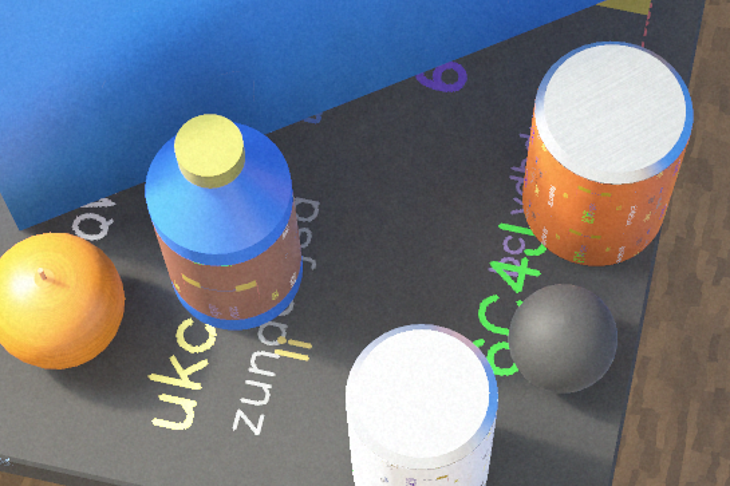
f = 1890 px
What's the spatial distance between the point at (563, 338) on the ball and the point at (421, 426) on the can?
117 millimetres

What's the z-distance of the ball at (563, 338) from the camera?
894 millimetres

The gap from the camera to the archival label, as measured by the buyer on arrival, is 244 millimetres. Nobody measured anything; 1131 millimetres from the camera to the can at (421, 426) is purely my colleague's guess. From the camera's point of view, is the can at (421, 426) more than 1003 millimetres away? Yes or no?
No

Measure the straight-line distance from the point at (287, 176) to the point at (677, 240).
852 millimetres

